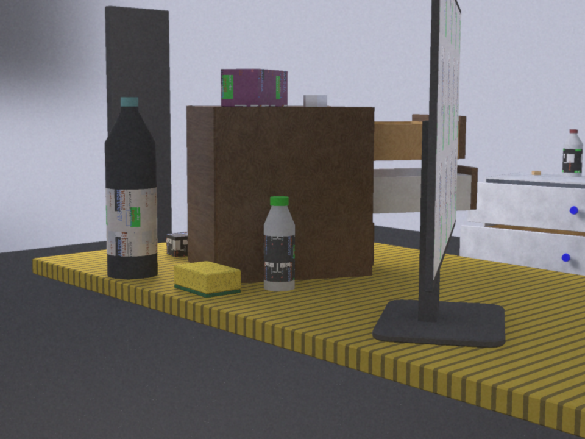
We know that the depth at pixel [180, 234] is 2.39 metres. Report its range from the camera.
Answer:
2.39 metres
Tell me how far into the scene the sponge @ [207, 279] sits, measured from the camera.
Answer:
1.87 metres
